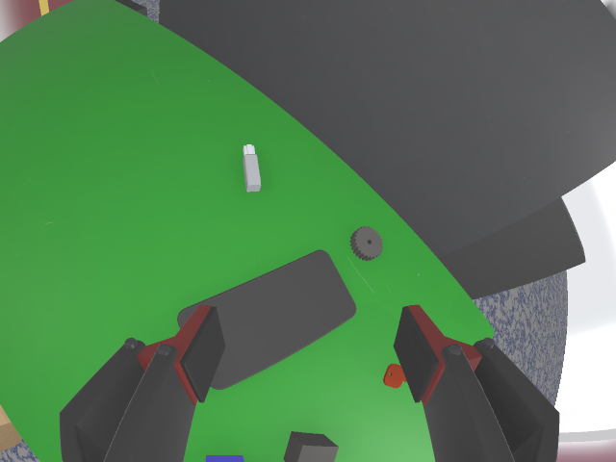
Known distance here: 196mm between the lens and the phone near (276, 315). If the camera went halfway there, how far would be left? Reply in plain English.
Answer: It works out to 98mm.
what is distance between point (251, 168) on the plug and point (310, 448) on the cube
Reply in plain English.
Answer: I get 259mm.
